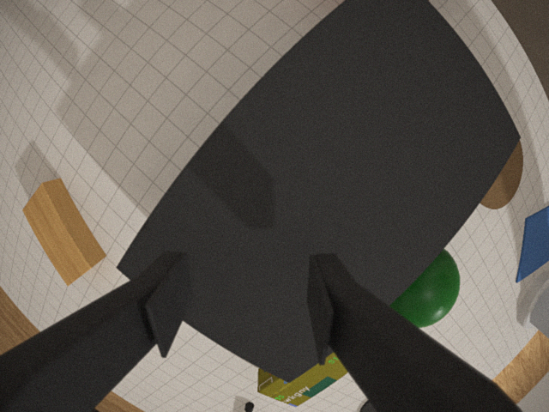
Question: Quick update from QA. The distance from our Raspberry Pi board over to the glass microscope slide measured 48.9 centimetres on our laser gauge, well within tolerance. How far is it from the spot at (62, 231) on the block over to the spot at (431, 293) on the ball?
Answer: about 26.5 centimetres

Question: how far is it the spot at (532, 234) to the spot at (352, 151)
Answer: about 28.6 centimetres

